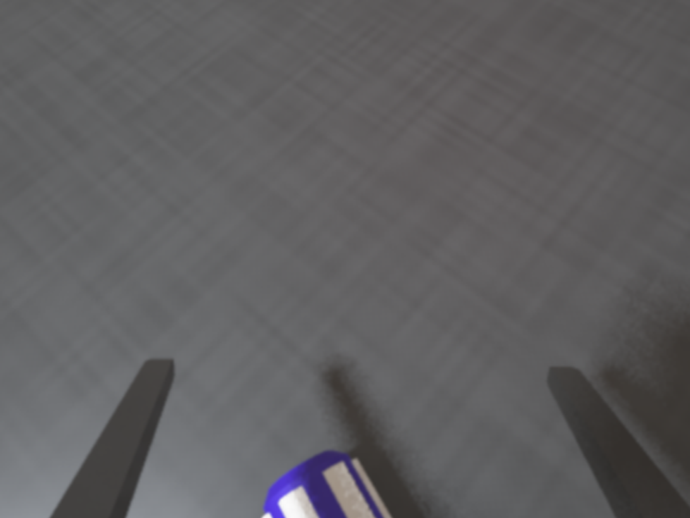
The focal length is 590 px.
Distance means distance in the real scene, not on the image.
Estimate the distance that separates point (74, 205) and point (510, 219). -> 158 millimetres.
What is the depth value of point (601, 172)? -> 213 millimetres.
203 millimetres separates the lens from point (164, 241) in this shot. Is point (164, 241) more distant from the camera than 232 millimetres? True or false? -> False.
